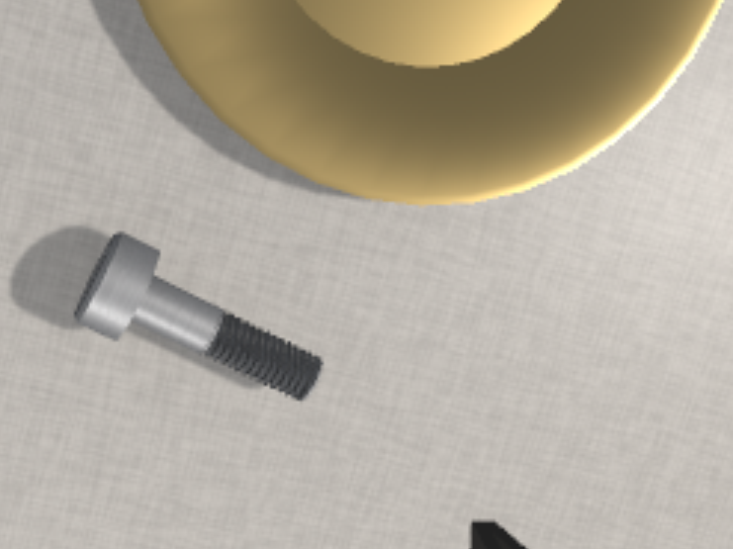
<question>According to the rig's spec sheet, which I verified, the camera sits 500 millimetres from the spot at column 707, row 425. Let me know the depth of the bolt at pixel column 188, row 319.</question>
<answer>391 millimetres.</answer>
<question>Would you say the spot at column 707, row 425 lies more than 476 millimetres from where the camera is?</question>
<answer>Yes.</answer>
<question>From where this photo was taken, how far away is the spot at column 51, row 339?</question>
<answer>408 millimetres.</answer>
